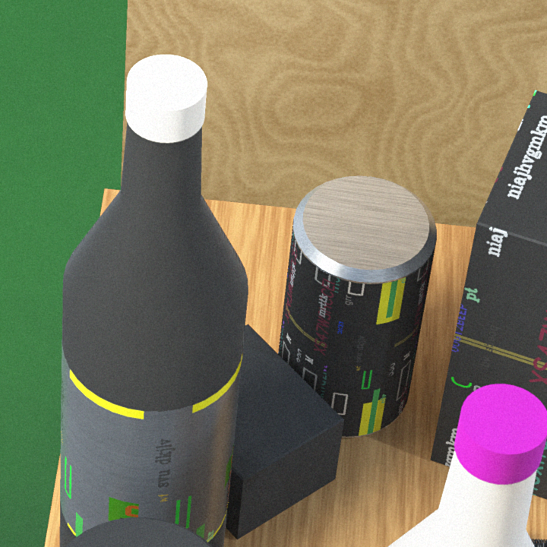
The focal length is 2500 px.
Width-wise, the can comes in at 6.4cm.
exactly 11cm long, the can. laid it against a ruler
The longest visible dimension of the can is 11cm.
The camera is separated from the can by 108.4cm.
